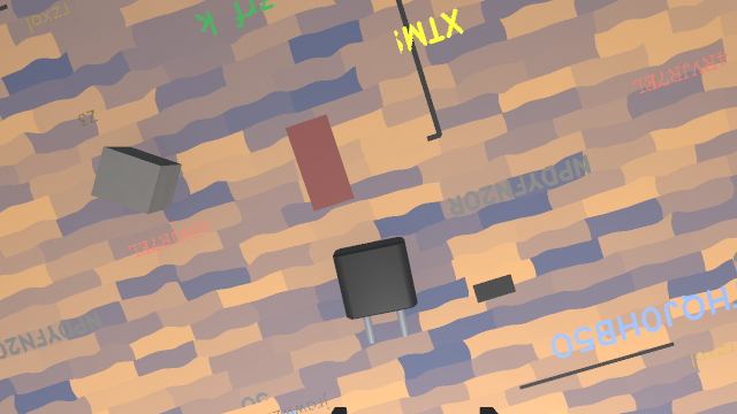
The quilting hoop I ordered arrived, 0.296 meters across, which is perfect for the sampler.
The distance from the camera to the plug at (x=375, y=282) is 0.239 meters.
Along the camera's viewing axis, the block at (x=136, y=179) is 0.228 meters out.
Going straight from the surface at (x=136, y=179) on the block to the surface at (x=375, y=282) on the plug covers 0.133 meters.
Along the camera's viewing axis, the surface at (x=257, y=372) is 0.265 meters out.
